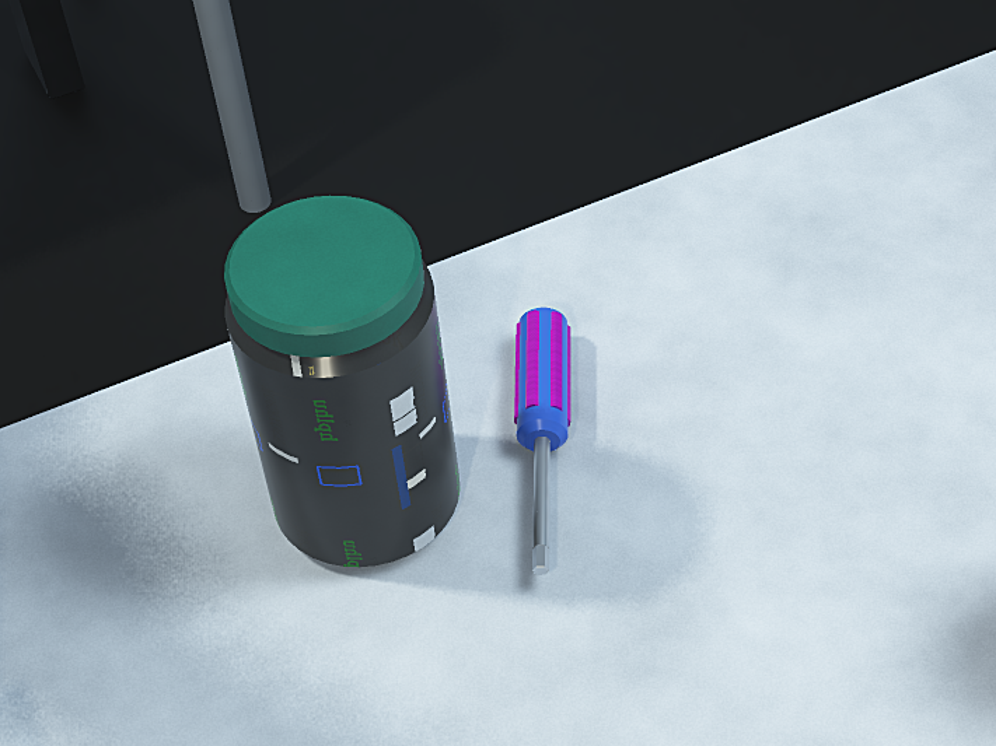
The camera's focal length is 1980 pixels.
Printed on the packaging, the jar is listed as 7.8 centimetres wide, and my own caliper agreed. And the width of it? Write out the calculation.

Physical size = 7.8 cm (given)
There's nothing to calculate: the width is 7.8 cm.
